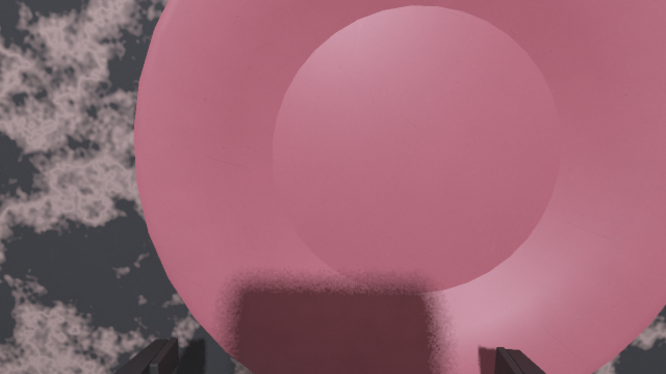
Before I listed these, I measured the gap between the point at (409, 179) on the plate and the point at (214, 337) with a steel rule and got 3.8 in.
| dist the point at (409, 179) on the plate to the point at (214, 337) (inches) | 3.8 |
